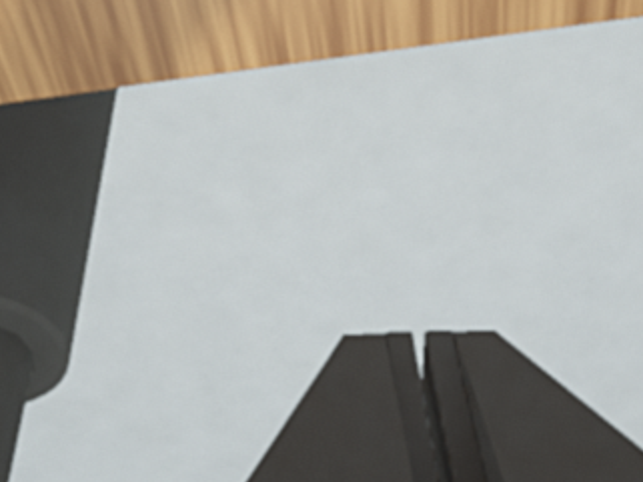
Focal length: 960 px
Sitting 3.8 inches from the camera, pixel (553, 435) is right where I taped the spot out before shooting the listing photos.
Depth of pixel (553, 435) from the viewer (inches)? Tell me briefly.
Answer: Based on your figure, 3.8 inches.
